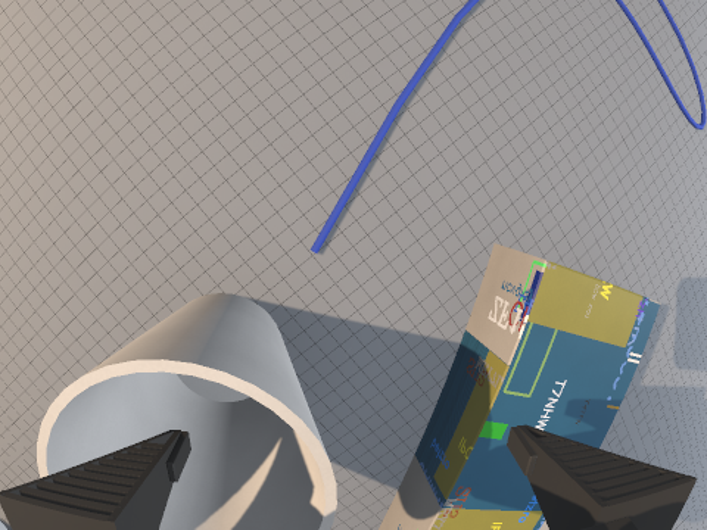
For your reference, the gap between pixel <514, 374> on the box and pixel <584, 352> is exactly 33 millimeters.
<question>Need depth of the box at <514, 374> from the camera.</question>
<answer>157 millimeters</answer>
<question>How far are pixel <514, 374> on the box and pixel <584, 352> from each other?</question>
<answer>33 millimeters</answer>
